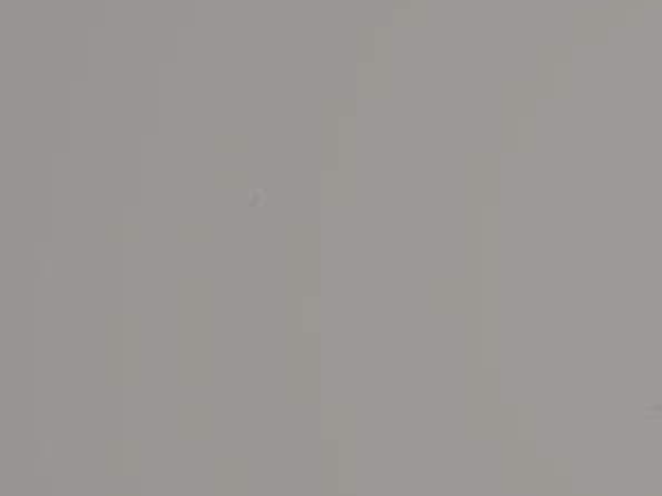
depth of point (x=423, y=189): 31 cm
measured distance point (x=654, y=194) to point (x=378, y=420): 8.5 cm
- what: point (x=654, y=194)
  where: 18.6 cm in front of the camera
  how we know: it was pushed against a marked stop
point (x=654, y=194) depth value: 18.6 cm
